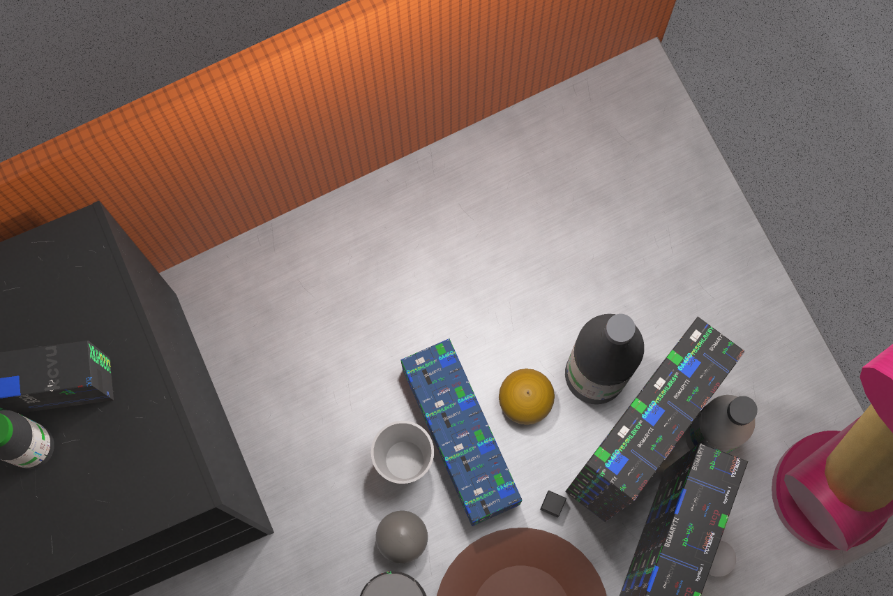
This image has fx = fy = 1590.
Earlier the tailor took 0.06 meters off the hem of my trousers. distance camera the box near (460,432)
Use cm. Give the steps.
Actual size ≈ 6.5 cm
Opposite edges: (435, 443), (486, 420)
Apparent size = √((486 − 435)² + (443 − 420)²) = 56 px
Depth = focal length × actual size / apparent size = 1590 × 6.5 / 56 = 184.6 cm
